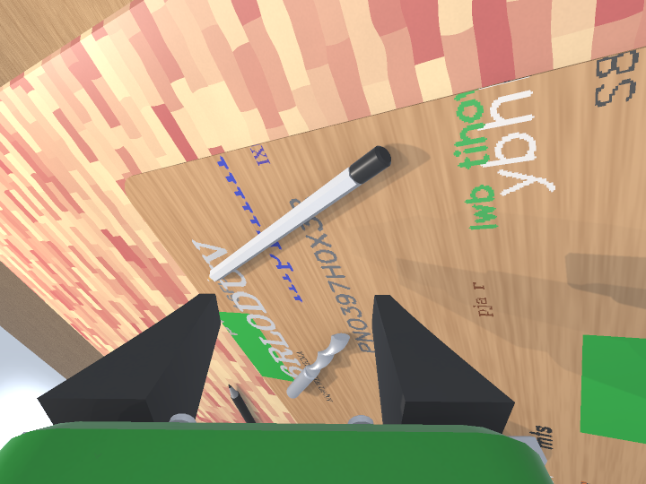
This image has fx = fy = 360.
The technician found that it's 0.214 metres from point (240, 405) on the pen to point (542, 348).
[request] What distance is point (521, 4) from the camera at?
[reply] 0.068 metres
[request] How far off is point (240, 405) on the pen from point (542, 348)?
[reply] 0.214 metres
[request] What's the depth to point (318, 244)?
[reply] 0.13 metres
